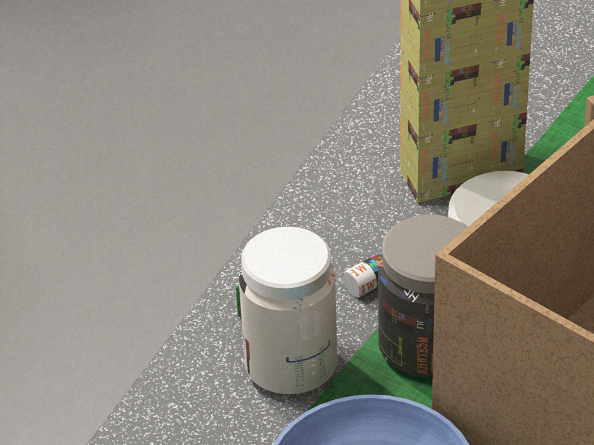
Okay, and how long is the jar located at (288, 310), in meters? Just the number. 0.12
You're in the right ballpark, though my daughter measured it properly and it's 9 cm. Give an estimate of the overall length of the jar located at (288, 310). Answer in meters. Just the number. 0.09
